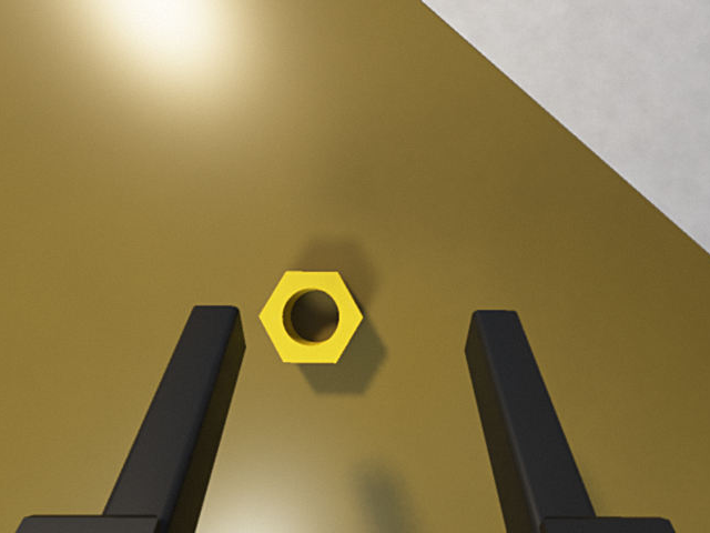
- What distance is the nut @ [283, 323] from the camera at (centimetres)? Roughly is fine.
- Around 20 cm.
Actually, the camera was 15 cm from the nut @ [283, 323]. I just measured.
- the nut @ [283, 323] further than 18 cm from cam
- No.
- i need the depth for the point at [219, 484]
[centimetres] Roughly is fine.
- Around 16 cm.
